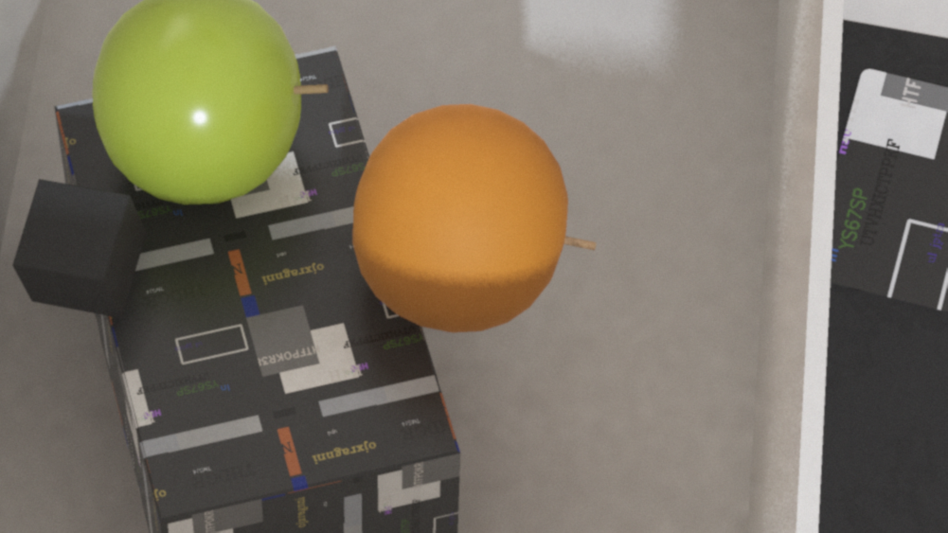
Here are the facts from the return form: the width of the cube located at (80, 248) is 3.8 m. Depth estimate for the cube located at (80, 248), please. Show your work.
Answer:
3.8 m can't be right, so I'll go by the picture.
True size ≈ 3.8 cm
Edge pixels: (20, 237), (139, 259)
Size in the image = sqrt((139 - 20)^2 + (259 - 237)^2) = 121 px
Focal length ≈ 3680 px
Distance = focal length * true size / size in the image = 3680 * 3.8 / 121 = 115.6 cm
